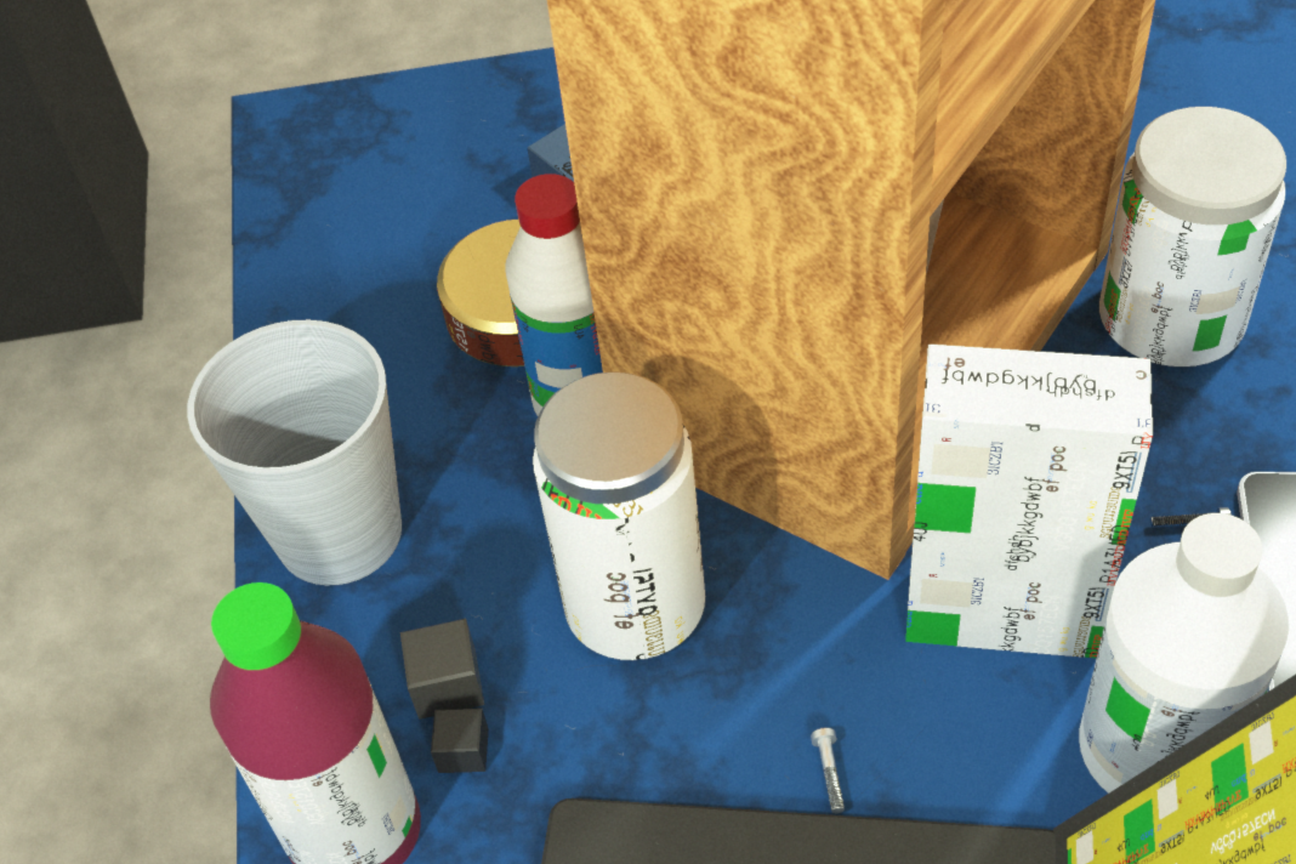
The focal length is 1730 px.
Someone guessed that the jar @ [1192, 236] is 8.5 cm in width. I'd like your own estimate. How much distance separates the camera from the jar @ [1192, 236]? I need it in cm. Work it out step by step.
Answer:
True size ≈ 7.5 cm
Endpoints: (1115, 221), (1268, 251)
Apparent size = √((1268 - 1115)² + (251 - 221)²) = 156 px
Depth = focal length · true size / apparent size = 1730 · 7.5 / 156 = 83.2 cm
